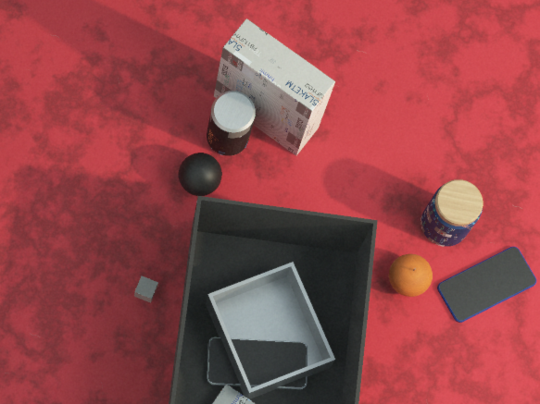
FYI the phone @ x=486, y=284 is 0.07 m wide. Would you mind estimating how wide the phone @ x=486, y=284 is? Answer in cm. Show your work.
True size = 7.0 cm, as given
So the width is 7.0 cm.
